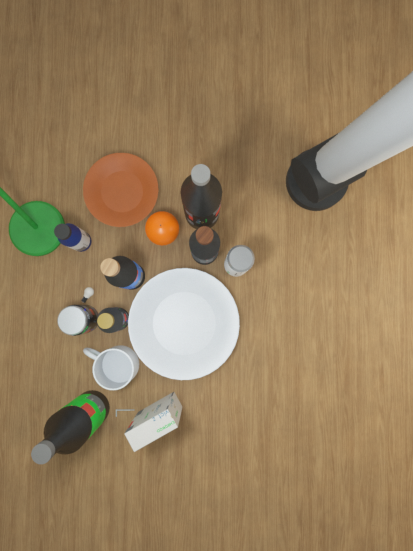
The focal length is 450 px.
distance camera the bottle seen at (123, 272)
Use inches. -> 31.7 in
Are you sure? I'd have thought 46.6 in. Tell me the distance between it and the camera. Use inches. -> 31.7 in
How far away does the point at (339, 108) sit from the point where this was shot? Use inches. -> 39.9 in
